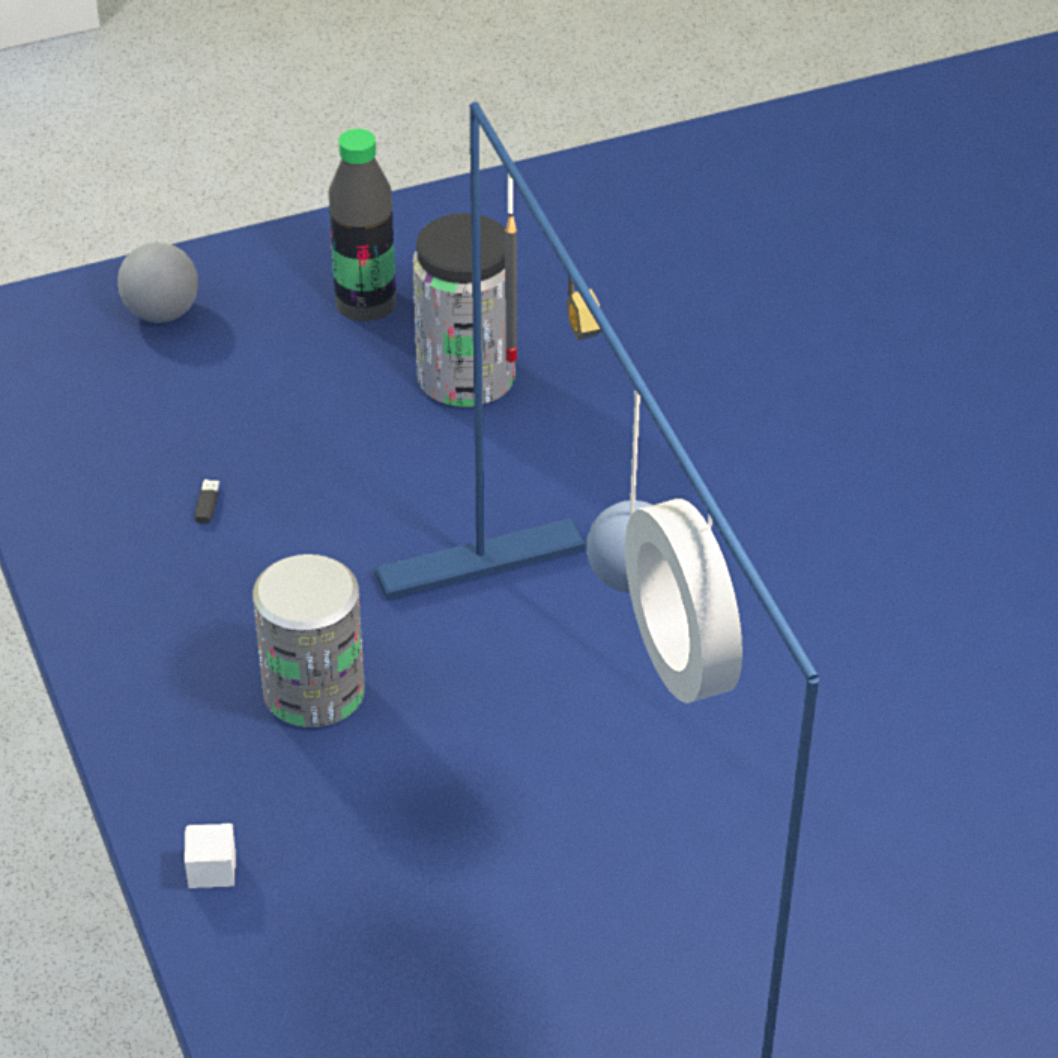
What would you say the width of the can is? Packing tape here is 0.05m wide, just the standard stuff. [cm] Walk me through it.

Depth ≈ 183.1 cm
Edge pixels: (259, 644), (361, 637)
Apparent size = √((361 − 259)² + (644 − 637)²) = 102 px
Focal length ≈ 2610 px
Real size = depth × apparent size / focal length = 183.1 × 102 / 2610 = 7.2 cm
